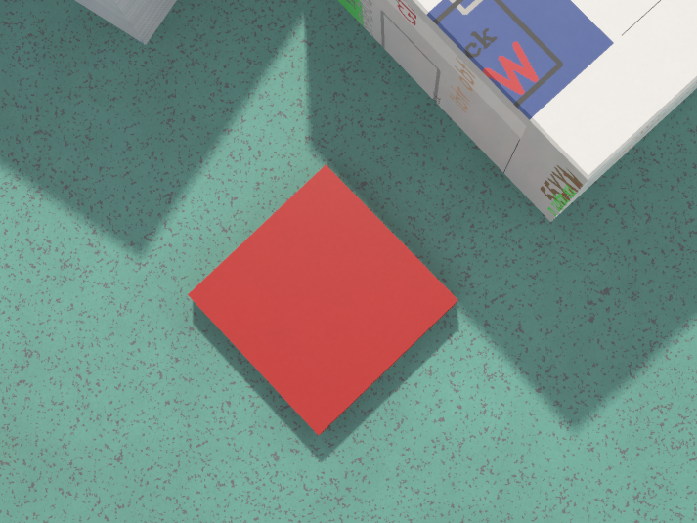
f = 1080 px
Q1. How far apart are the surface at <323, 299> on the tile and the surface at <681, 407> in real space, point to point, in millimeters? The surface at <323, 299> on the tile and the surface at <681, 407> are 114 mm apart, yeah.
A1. 114 mm

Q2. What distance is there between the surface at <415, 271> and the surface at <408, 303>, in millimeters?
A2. 10 mm

